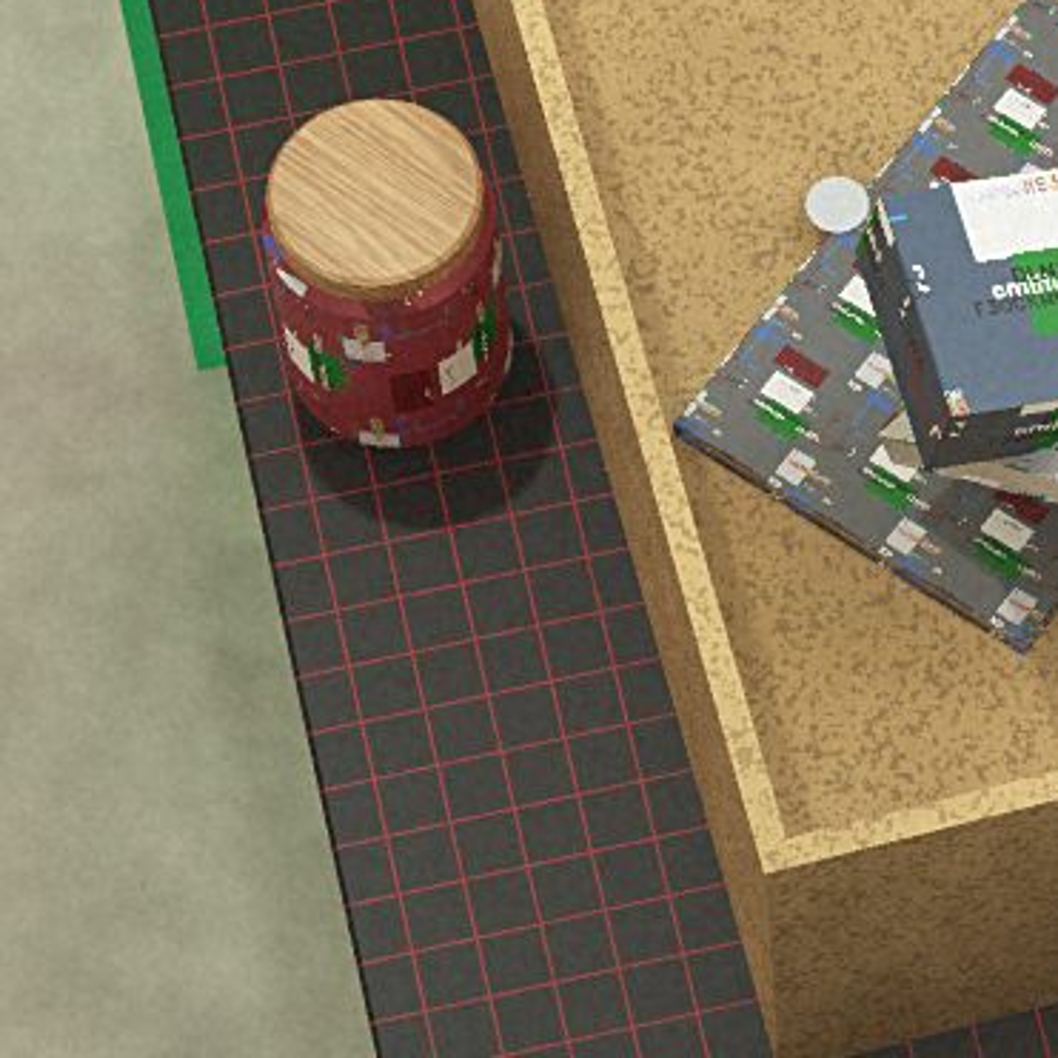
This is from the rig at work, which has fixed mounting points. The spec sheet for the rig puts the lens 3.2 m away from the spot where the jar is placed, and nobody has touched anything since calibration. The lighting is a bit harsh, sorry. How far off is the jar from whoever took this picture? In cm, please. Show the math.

Distance ~ 320.0 cm, as given
Answer: 320.0 cm
